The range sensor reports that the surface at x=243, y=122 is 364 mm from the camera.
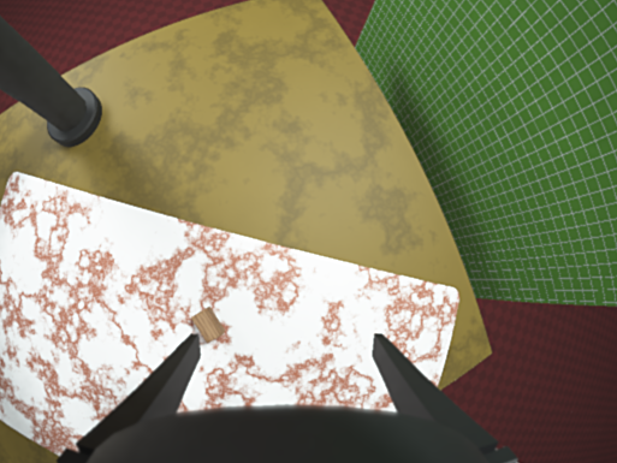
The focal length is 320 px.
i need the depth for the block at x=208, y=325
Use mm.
304 mm

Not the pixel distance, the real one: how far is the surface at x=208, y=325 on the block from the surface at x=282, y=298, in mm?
85 mm

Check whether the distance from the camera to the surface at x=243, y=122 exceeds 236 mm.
Yes

